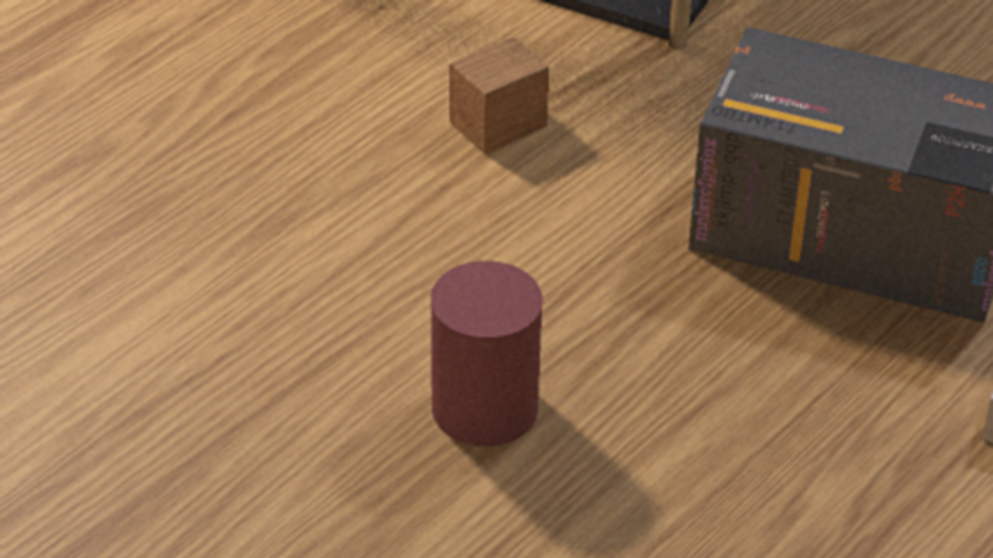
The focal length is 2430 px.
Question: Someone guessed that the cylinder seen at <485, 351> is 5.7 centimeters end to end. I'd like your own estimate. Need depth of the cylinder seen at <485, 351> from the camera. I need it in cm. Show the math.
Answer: Real size ≈ 7.3 cm
Endpoints: (485, 260), (485, 446)
Size in pixels = 446 - 260 = 186 px
Distance from the camera = focal length * real size / size in pixels = 2430 * 7.3 / 186 = 95.4 cm
